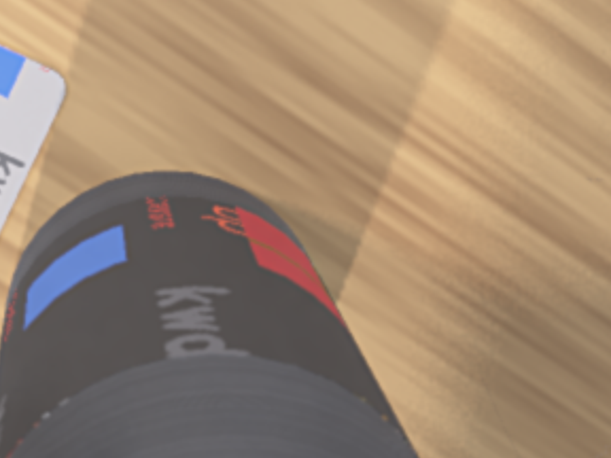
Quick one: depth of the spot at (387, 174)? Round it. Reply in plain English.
It's about 21 centimeters away.
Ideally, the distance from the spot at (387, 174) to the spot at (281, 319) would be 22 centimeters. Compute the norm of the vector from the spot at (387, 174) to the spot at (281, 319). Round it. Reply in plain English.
I'd say 7 centimeters.
